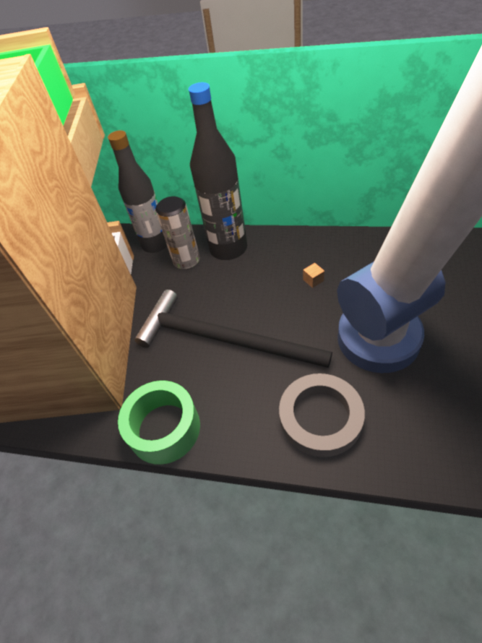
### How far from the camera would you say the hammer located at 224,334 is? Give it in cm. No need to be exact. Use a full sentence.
The camera is separated from the hammer located at 224,334 by 69 centimeters.

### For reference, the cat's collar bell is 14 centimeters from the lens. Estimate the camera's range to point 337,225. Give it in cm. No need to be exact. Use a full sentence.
The z-distance from the camera to point 337,225 is 113 centimeters.

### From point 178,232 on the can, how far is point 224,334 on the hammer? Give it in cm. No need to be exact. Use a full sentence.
Point 178,232 on the can and point 224,334 on the hammer are 20 centimeters apart.

